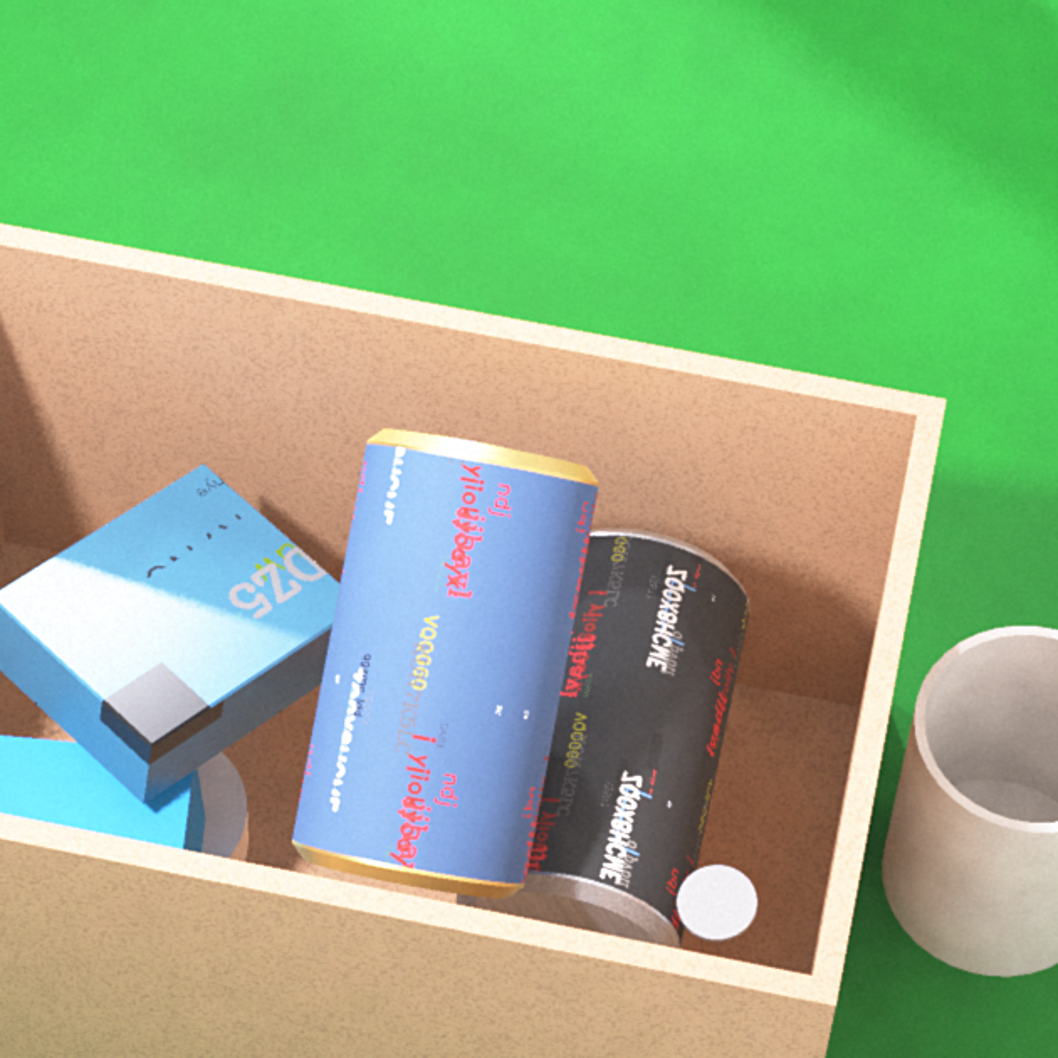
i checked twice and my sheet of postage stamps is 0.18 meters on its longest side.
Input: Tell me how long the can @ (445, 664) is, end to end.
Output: 0.121 meters
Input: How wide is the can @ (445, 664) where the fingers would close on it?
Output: 0.065 meters
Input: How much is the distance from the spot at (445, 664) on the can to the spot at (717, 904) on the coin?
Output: 0.12 meters
